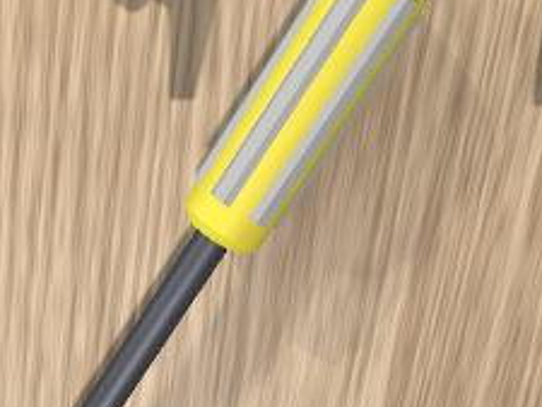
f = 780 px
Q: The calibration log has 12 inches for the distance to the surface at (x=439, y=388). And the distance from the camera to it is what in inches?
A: 12 inches
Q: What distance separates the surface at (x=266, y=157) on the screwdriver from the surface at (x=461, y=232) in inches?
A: 3.4 inches
